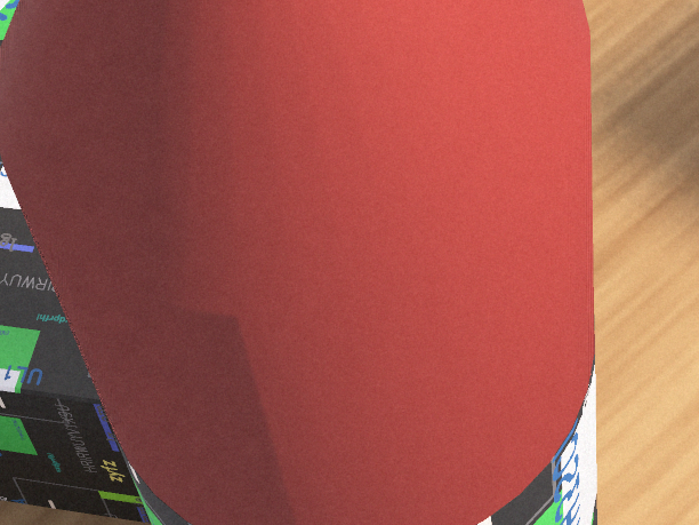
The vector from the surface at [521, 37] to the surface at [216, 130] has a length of 4.5 cm.
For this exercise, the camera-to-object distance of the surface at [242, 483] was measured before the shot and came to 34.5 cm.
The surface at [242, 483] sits 34.5 cm from the camera.
